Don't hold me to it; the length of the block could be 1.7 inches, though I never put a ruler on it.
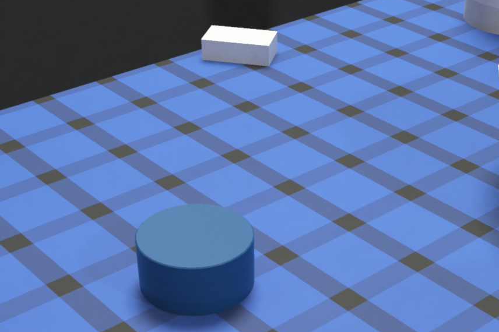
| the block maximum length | 1.6 inches |
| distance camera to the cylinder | 11.9 inches |
